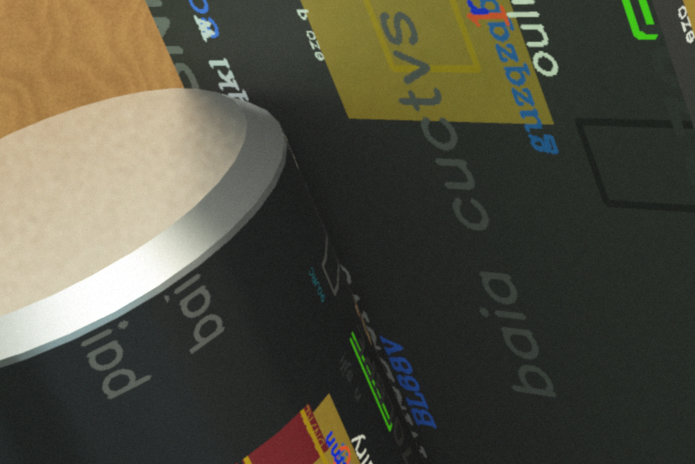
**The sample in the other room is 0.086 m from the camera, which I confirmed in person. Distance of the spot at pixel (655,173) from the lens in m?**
0.262 m.

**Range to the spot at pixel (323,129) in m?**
0.302 m.

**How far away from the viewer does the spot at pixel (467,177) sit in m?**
0.287 m.

